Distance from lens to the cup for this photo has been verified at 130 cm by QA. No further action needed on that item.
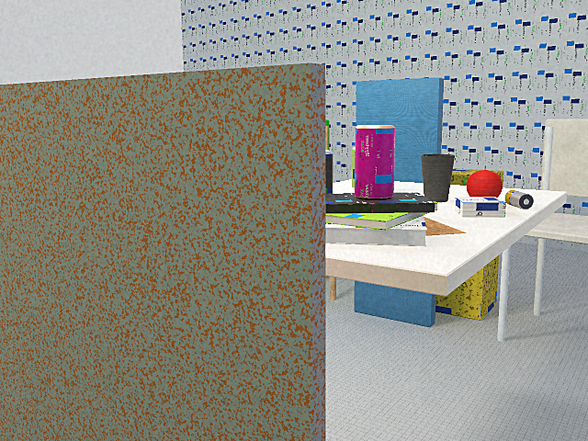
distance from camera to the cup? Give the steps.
Distance from the camera = 130.0 cm (given)
Answer: 130.0 cm
